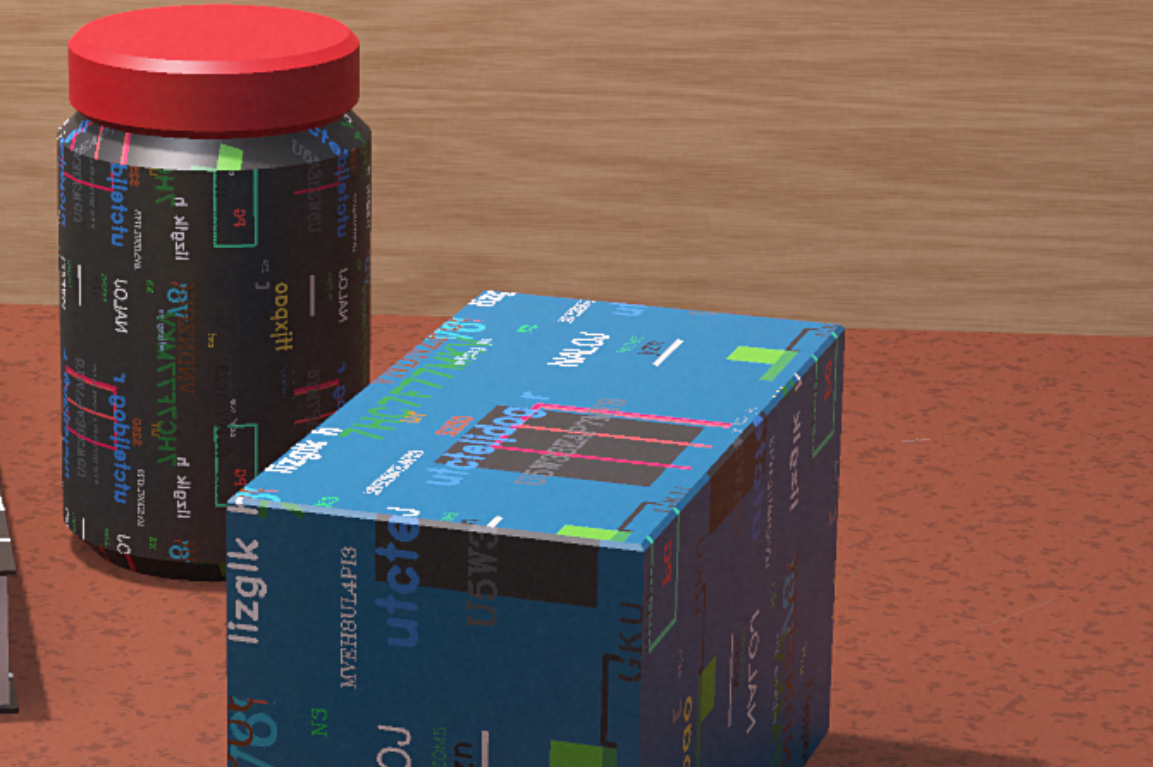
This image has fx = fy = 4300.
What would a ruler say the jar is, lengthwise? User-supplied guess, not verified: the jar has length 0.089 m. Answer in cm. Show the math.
Depth ~ 83.6 cm
Opposite edges: (214, 6), (214, 580)
Size in pixels = 580 - 6 = 574 px
True size = depth * size in pixels / focal length = 83.6 * 574 / 4300 = 11.2 cm
